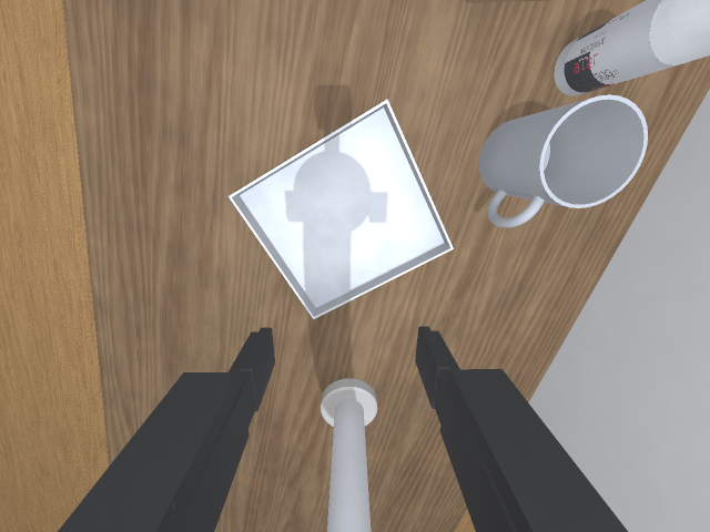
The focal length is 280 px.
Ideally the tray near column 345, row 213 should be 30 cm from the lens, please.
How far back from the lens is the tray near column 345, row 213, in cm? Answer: 34.5 cm
